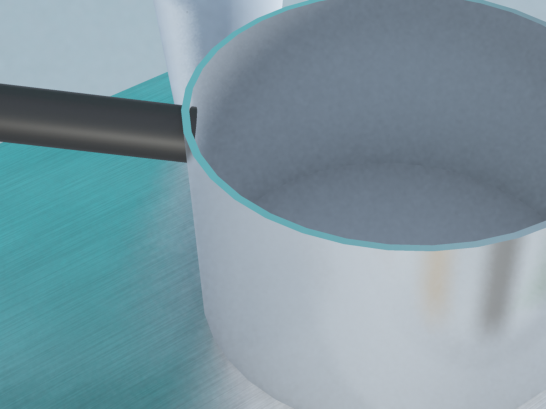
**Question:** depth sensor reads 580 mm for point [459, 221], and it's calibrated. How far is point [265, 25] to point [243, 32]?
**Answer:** ~14 mm

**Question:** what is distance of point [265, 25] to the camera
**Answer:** ~543 mm

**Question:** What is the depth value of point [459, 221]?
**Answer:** 580 mm

